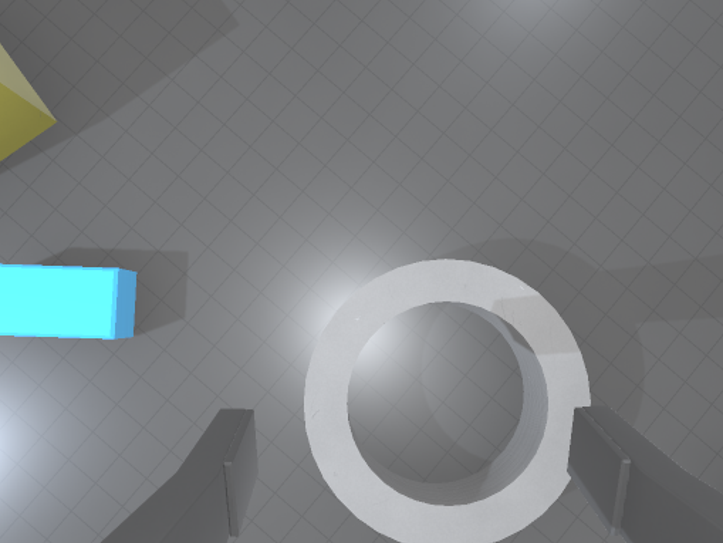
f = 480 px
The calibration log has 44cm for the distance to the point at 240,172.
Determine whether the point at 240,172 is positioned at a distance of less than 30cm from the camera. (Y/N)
N

